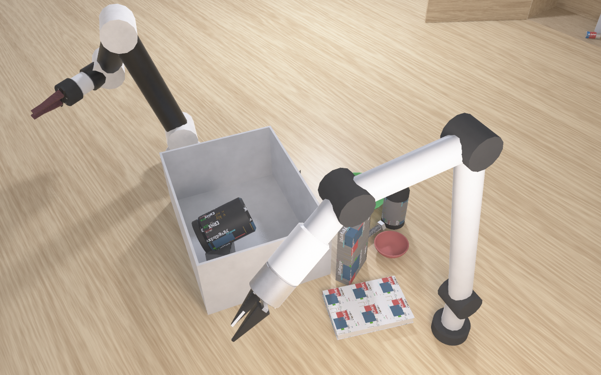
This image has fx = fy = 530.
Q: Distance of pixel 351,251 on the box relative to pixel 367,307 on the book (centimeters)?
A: About 13.2 cm
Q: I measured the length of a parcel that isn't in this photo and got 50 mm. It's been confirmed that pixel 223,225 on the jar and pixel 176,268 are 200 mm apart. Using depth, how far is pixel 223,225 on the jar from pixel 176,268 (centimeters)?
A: 20 cm
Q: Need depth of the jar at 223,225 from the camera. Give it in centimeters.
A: About 121.3 cm
